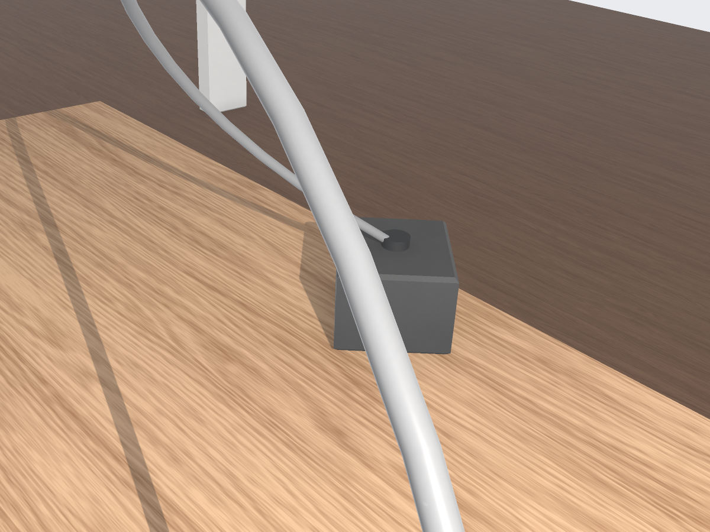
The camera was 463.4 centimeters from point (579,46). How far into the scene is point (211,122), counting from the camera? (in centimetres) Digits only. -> 330.1
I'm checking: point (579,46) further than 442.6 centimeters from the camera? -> Yes
